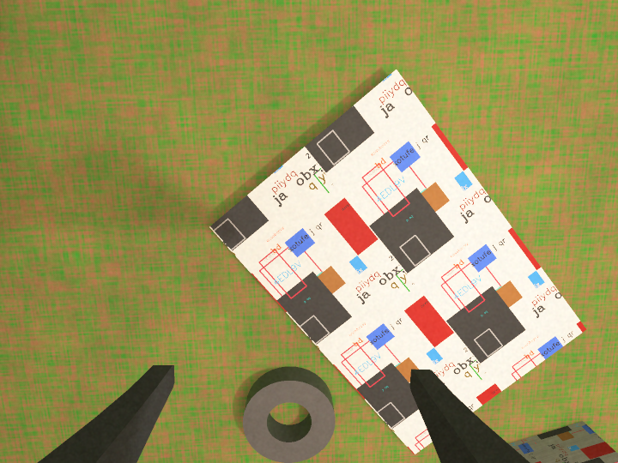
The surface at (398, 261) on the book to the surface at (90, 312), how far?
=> About 21.9 cm.
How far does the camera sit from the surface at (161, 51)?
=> About 25.3 cm.
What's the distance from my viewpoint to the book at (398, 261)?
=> About 26.8 cm.
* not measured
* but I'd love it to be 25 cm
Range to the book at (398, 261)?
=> About 26.8 cm.
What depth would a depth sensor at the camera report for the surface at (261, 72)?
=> About 25.8 cm.
